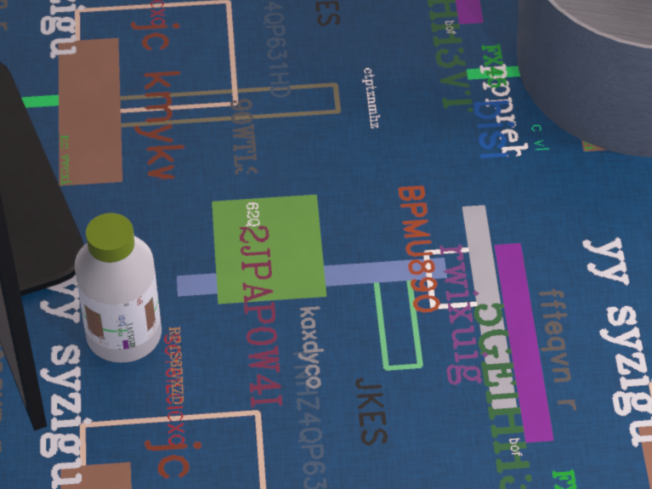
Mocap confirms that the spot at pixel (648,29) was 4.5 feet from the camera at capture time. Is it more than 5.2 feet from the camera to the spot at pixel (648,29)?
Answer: no
